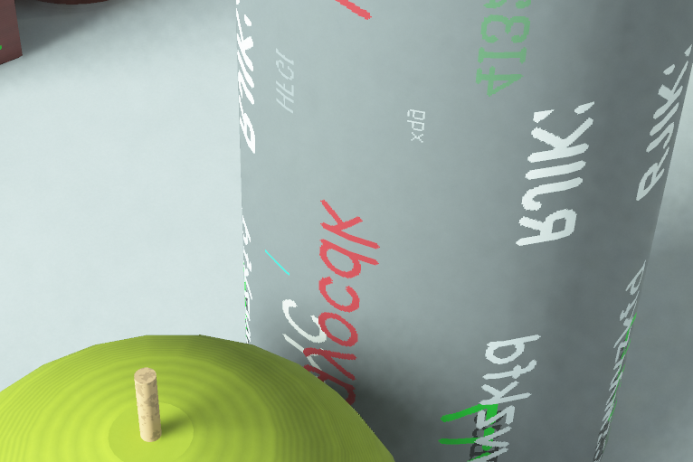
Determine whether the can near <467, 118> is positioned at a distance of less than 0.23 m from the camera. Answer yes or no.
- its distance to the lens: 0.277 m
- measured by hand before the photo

No.

